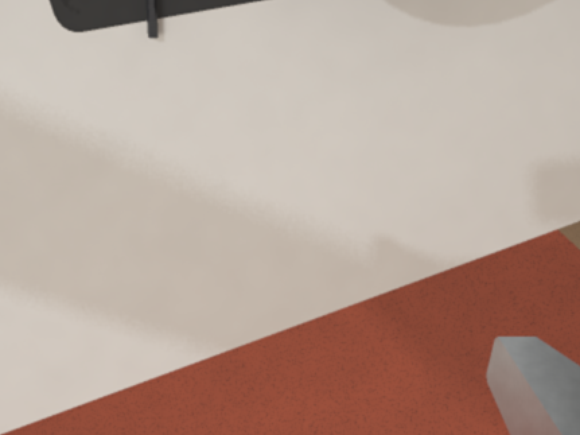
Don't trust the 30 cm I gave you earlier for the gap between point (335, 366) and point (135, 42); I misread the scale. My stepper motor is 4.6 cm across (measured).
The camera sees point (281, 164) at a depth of 30.1 cm.
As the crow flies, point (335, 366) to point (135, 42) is 45.8 cm.
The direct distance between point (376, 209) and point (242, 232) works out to 8.2 cm.
